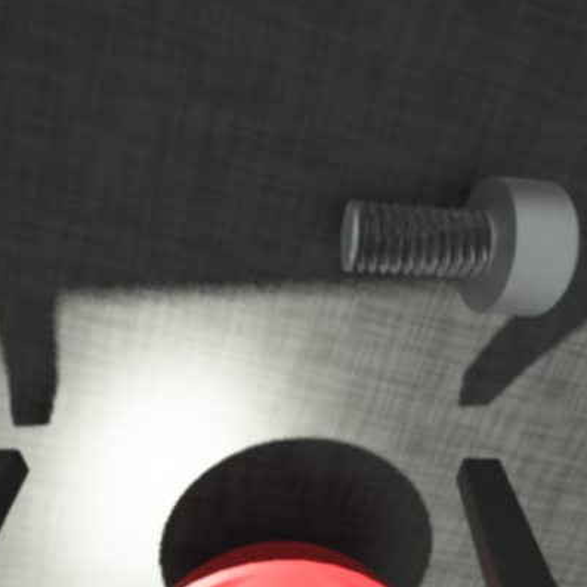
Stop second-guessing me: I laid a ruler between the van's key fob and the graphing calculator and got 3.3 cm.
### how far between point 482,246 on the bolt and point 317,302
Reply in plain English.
From point 482,246 on the bolt to point 317,302 it is 4.4 cm.

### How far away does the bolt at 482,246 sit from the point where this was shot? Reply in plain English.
In camera coordinates, the bolt at 482,246 has a depth of 10.5 cm.

